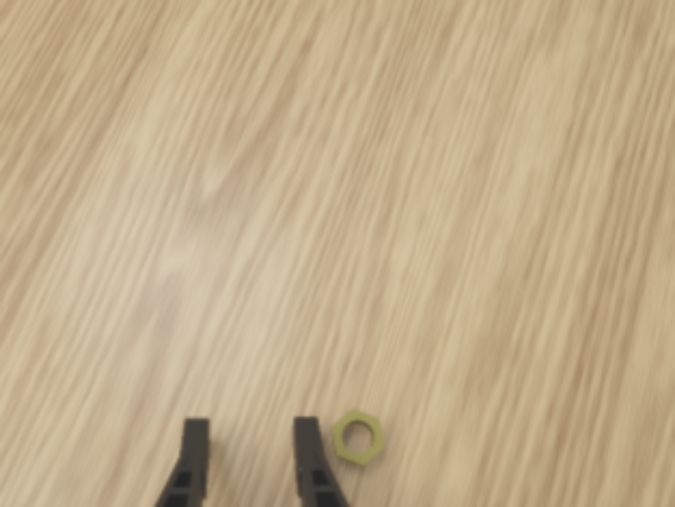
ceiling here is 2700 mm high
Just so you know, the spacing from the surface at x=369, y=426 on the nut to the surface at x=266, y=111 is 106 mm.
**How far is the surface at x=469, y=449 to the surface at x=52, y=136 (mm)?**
160

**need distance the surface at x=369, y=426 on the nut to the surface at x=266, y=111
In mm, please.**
106

